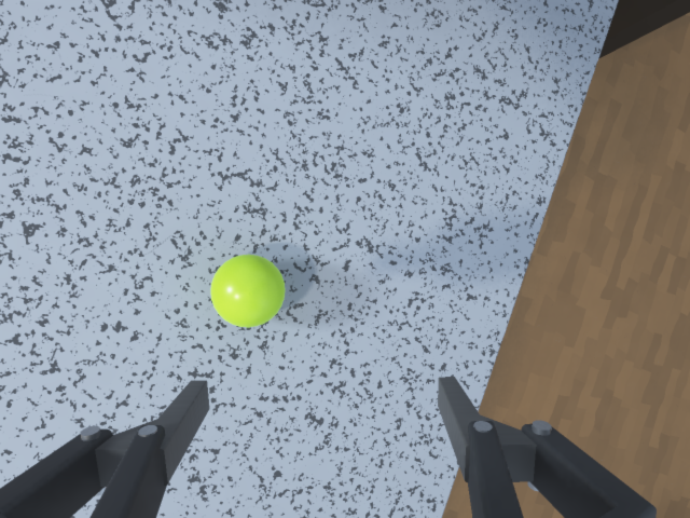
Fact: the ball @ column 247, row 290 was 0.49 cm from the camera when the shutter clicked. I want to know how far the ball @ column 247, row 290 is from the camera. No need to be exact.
0.49 cm can't be right. It looks like about 25 cm.
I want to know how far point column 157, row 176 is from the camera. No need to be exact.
28 cm
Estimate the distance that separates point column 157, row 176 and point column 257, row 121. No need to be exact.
7 cm
